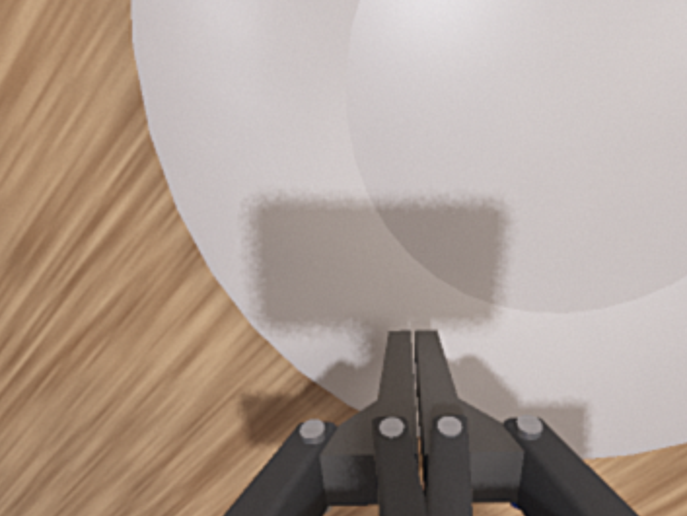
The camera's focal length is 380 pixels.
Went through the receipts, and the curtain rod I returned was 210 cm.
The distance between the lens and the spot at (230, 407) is 16 cm.
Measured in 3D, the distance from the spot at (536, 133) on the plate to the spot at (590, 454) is 11 cm.
